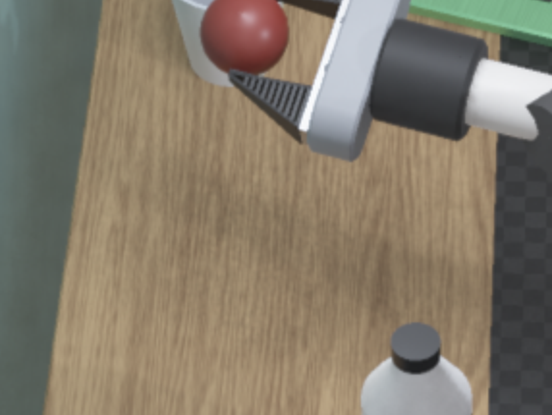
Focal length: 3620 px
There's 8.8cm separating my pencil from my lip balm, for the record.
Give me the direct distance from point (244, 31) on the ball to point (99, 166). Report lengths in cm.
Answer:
28cm
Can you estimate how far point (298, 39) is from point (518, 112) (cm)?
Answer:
38cm
